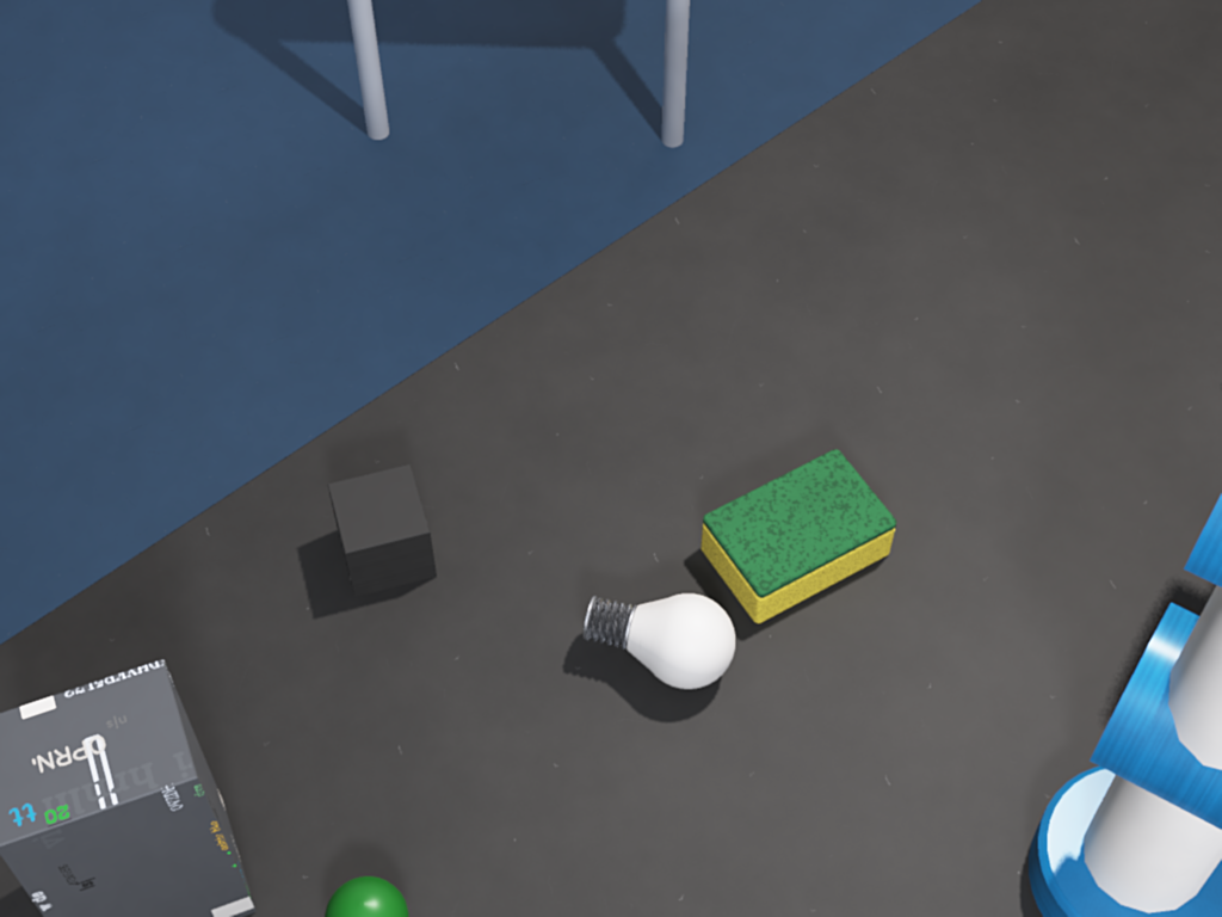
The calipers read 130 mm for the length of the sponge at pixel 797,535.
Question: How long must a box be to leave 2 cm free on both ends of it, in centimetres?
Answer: That would be 17 cm.

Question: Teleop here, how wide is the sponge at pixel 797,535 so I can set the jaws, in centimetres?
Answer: The true width of the sponge at pixel 797,535 is 8.9 cm.

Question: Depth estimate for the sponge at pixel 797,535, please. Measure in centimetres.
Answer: Relative to the camera, the sponge at pixel 797,535 sits at a depth of 133.8 cm.

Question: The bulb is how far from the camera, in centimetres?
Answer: The camera sees the bulb at a depth of 127 cm.

